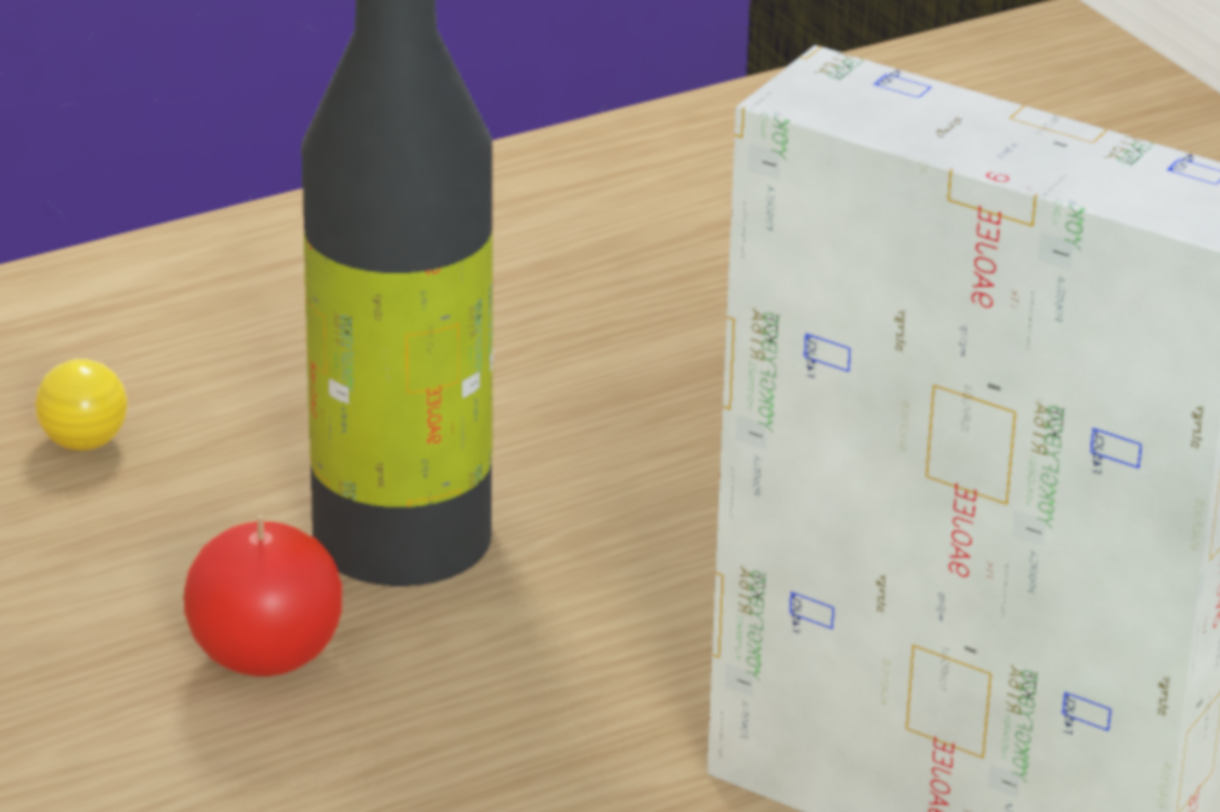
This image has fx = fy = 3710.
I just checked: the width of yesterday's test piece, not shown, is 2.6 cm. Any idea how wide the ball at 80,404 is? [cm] ~4 centimeters
